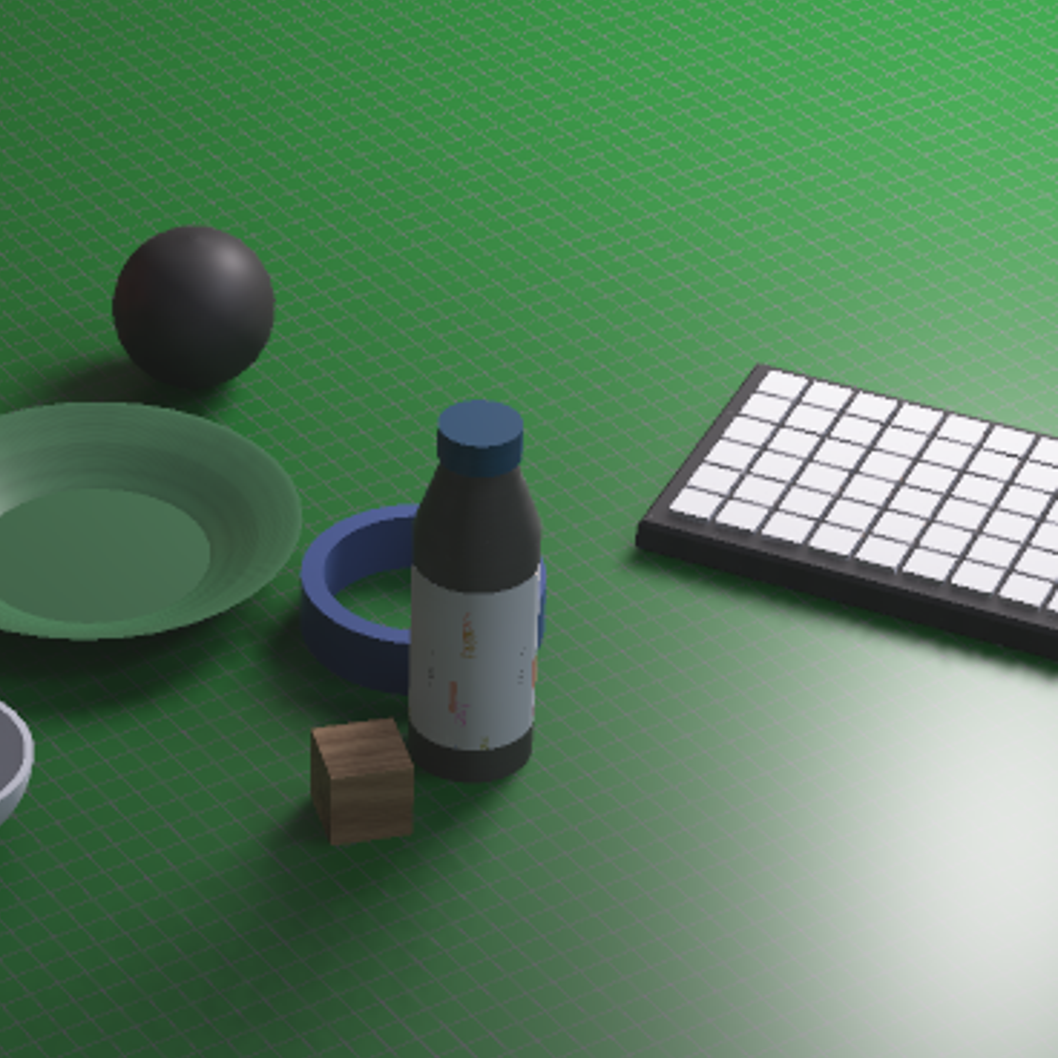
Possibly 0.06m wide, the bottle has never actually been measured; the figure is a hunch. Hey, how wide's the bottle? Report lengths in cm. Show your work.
Distance from the camera ≈ 163.9 cm
Opposite edges: (411, 589), (538, 592)
Size in pixels = √((538 − 411)² + (592 − 589)²) = 127 px
Focal length ≈ 4610 px
Actual size = distance from the camera × size in pixels ÷ focal length = 163.9 × 127 ÷ 4610 = 4.5 cm
